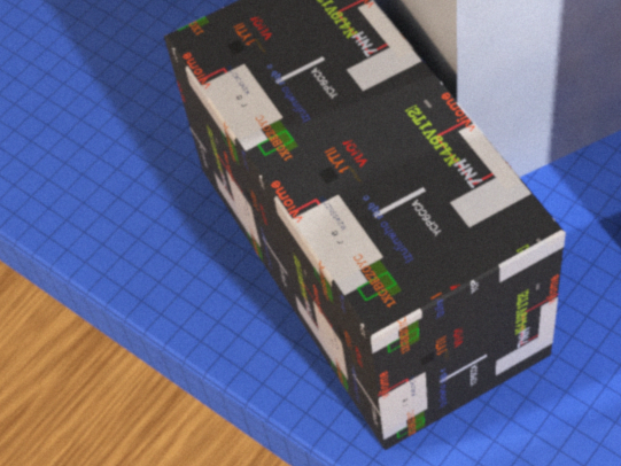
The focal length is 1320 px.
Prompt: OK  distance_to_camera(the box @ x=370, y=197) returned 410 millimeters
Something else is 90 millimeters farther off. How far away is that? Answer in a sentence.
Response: It works out to 500 millimeters.

